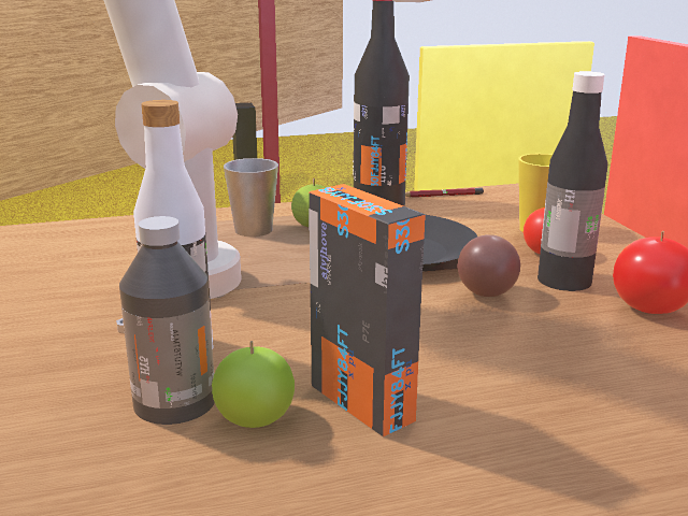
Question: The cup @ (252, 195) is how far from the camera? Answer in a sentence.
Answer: The camera is separated from the cup @ (252, 195) by 980 millimeters.

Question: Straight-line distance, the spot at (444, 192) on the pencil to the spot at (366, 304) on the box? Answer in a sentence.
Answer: A string stretched from the spot at (444, 192) on the pencil to the spot at (366, 304) on the box would measure 622 millimeters.

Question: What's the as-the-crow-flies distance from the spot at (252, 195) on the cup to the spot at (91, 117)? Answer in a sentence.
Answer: The segment joining the spot at (252, 195) on the cup and the spot at (91, 117) has a length of 3755 millimeters.

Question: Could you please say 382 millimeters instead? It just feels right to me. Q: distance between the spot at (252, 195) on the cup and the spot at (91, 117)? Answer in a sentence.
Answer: As the crow flies, the spot at (252, 195) on the cup to the spot at (91, 117) is 3755 millimeters.

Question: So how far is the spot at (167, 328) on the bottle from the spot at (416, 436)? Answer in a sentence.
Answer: From the spot at (167, 328) on the bottle to the spot at (416, 436) it is 208 millimeters.

